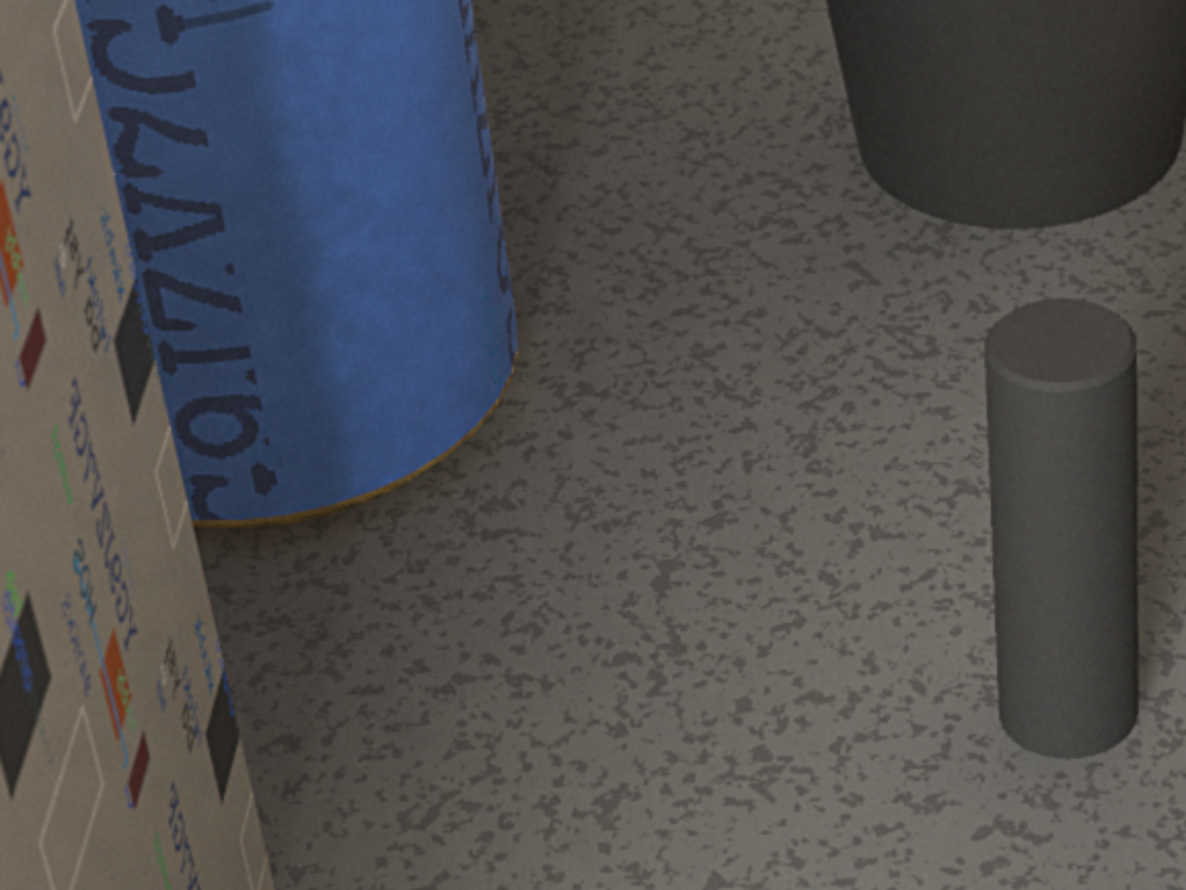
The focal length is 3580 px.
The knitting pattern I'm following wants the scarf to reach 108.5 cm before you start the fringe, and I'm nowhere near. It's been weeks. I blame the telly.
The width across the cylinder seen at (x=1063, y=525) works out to 1.8 cm.
